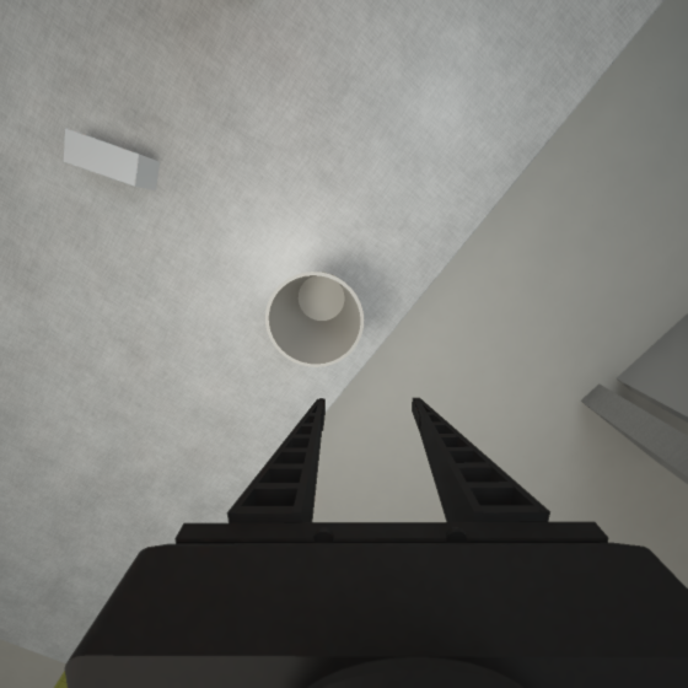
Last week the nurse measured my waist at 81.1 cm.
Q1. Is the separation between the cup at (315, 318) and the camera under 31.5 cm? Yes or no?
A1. No.

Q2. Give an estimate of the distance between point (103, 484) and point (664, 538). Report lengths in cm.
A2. 206.6 cm.

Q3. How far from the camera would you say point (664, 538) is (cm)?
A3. 141.6 cm.

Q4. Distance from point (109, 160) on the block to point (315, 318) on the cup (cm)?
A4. 25.9 cm.

